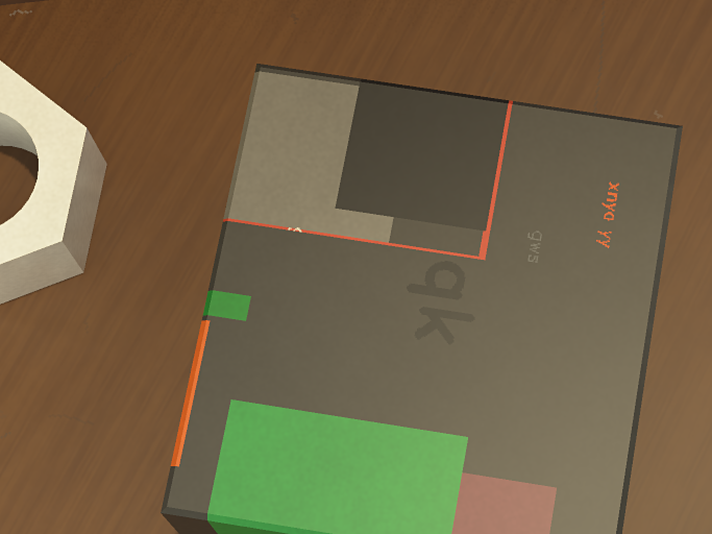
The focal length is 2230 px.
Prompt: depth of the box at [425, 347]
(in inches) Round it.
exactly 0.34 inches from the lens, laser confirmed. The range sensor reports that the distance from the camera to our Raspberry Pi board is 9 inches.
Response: It looks closer to 12 inches, so I'd double-check that 0.34 inches.

